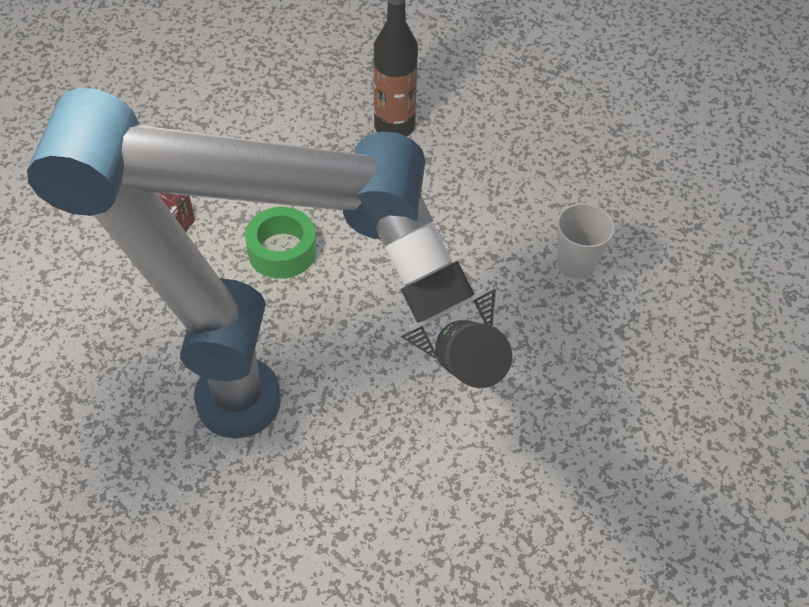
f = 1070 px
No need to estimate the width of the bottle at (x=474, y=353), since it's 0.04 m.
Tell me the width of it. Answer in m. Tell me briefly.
The width across the bottle at (x=474, y=353) works out to 0.04 m.

